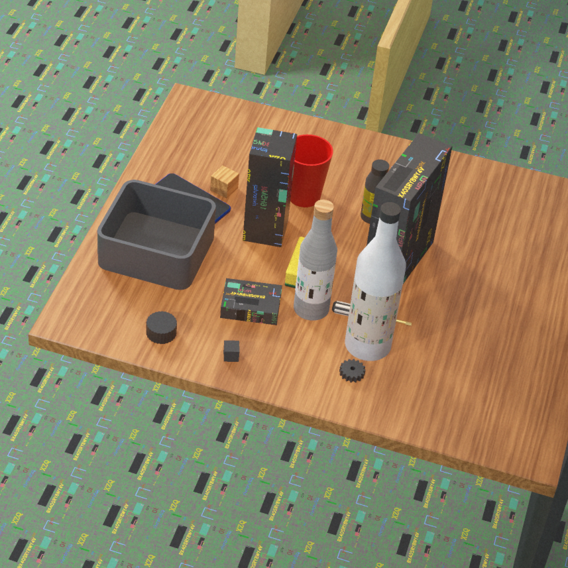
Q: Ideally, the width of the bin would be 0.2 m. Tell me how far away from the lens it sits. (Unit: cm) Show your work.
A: Actual span ≈ 18.8 cm
Edges: (103, 219), (209, 248)
Apparent span = √((209 − 103)² + (248 − 219)²) = 110 px
Focal length ≈ 1540 px
Distance = focal length × actual span ÷ apparent span = 1540 × 18.8 ÷ 110 = 263.2 cm
